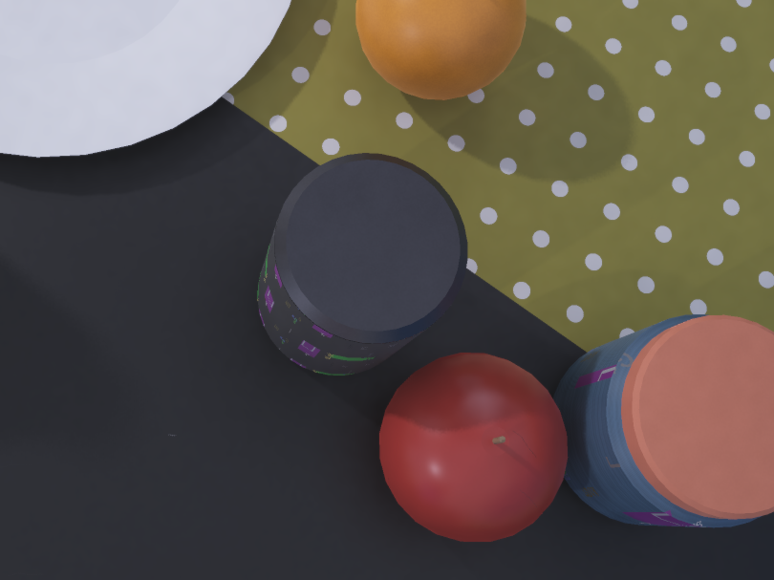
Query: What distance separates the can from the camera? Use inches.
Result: ~16.2 inches
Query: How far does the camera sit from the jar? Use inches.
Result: ~16.7 inches
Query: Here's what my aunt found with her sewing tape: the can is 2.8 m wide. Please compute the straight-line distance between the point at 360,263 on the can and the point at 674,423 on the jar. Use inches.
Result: ~5.3 inches
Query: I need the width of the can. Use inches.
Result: Roughly 2.8 inches. The 2.8 m figure must have the wrong number or unit.
